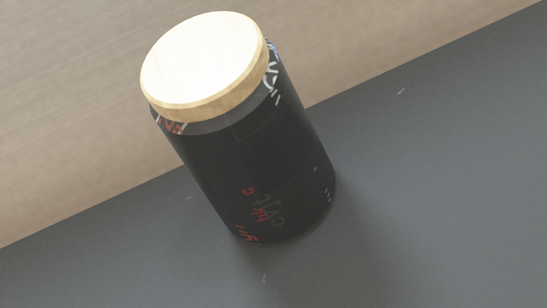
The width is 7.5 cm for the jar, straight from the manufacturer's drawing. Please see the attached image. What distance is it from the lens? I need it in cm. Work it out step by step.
Physical size ≈ 7.5 cm (given)
Endpoints: (180, 158), (299, 98)
Apparent size = √((299 − 180)² + (158 − 98)²) = 133 px
Focal length ≈ 930 px
Depth = focal length × physical size ÷ apparent size = 930 × 7.5 ÷ 133 = 52.4 cm
